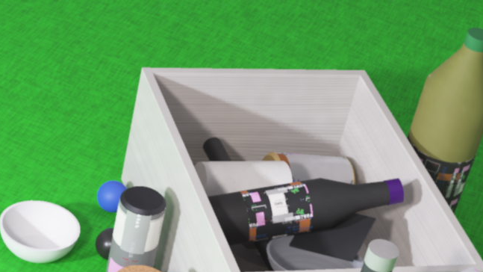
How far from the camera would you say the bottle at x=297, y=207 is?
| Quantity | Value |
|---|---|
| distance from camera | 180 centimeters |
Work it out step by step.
Distance ~ 180.0 cm (your figure)
There's nothing to calculate: the depth is 180.0 cm.
